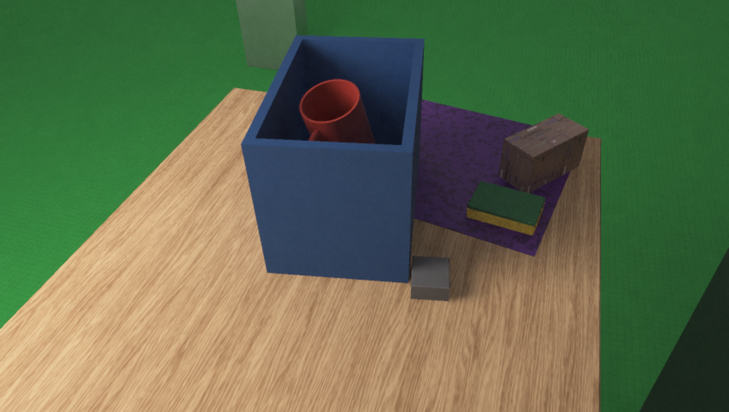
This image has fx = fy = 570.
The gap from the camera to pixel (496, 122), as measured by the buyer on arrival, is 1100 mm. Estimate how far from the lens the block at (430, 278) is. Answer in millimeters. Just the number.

766

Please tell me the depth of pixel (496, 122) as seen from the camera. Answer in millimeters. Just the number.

1100

